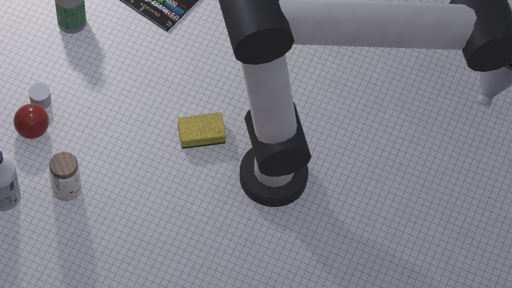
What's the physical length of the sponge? 0.09 m
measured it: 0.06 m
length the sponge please 0.06 m
